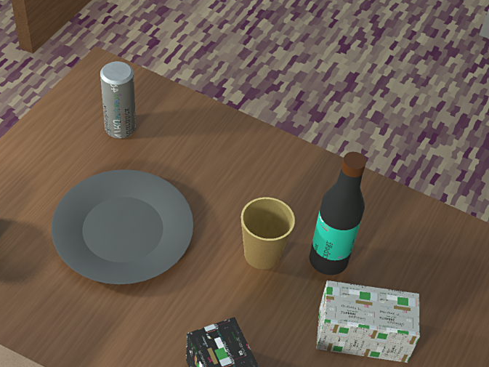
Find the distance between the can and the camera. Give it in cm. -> About 135.4 centimeters.
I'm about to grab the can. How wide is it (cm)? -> About 5.2 centimeters.
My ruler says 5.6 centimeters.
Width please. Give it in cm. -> 5.6 centimeters.
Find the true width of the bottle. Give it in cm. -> About 6.3 centimeters.
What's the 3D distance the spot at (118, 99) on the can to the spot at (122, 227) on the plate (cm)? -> About 22.5 centimeters.
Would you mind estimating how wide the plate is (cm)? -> About 23.4 centimeters.
